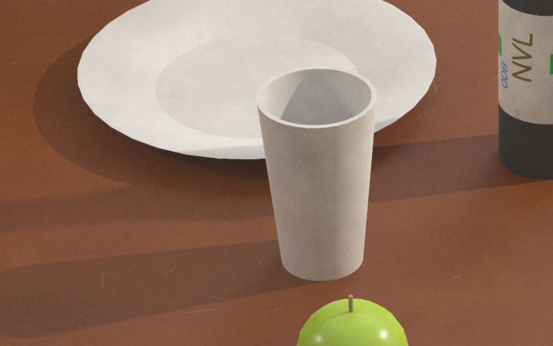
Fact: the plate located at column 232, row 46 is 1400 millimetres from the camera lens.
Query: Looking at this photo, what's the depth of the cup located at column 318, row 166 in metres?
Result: 1.19 m
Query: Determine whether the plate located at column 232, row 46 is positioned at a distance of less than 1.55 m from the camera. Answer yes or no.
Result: Yes
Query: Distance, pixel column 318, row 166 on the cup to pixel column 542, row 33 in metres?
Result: 0.13 m
